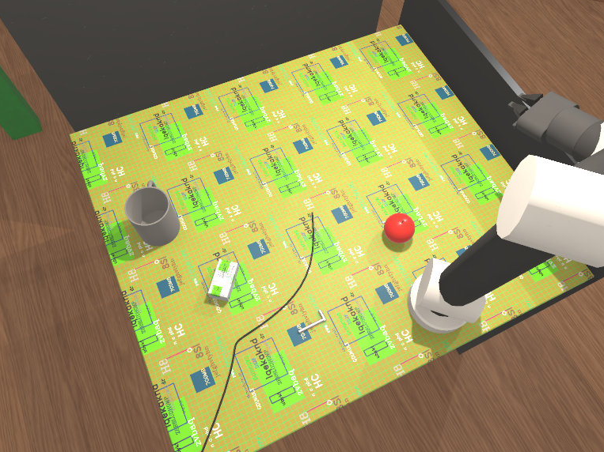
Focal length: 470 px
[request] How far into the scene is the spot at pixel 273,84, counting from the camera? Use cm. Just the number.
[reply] 125.4
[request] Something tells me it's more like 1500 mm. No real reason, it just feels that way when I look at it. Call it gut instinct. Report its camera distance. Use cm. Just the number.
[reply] 125.4
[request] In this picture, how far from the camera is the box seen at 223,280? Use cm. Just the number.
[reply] 98.2
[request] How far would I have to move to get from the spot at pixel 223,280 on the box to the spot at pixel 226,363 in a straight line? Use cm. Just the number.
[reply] 16.9
